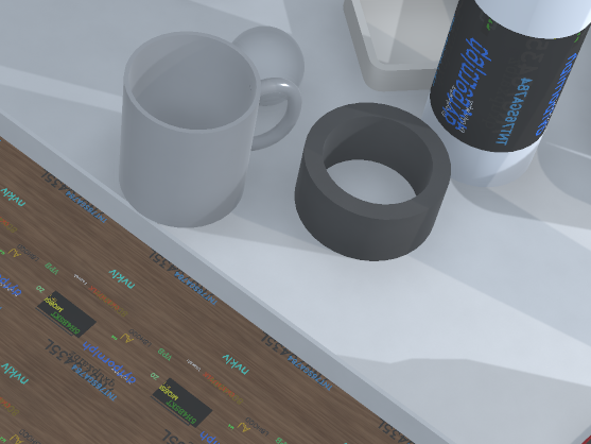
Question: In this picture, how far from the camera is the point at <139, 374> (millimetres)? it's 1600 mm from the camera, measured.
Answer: 1600 mm

